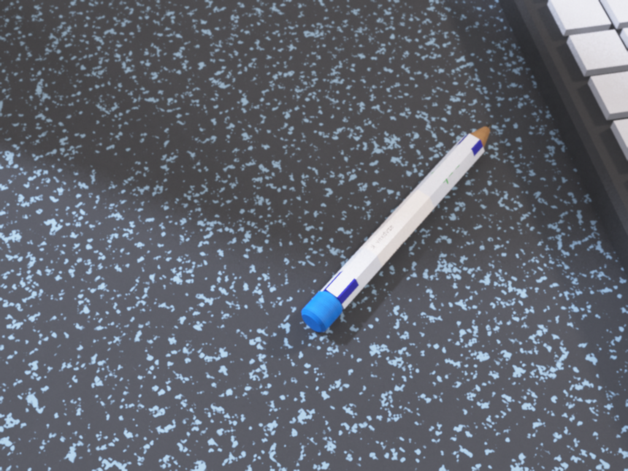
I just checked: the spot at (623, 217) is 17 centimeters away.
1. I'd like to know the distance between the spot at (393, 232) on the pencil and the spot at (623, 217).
5 centimeters
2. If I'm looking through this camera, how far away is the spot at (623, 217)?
17 centimeters
